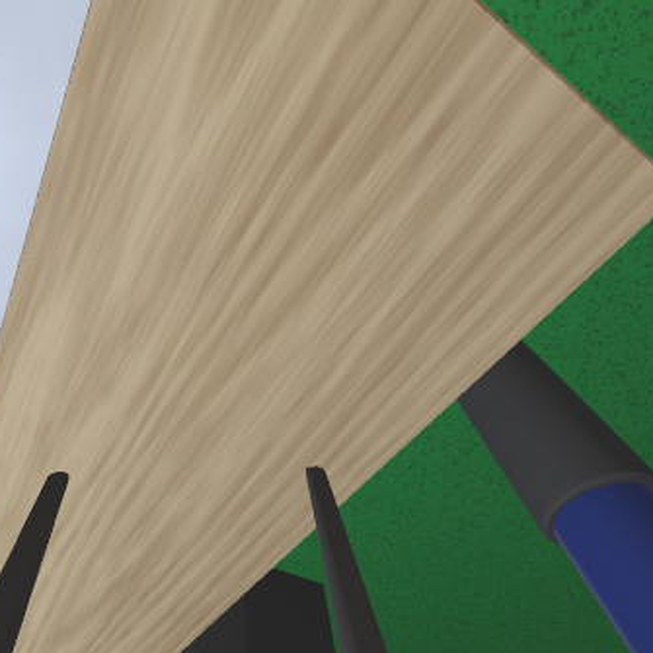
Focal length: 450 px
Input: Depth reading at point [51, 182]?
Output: 20.7 cm
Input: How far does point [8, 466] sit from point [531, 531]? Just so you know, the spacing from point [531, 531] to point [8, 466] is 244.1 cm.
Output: 244.1 cm
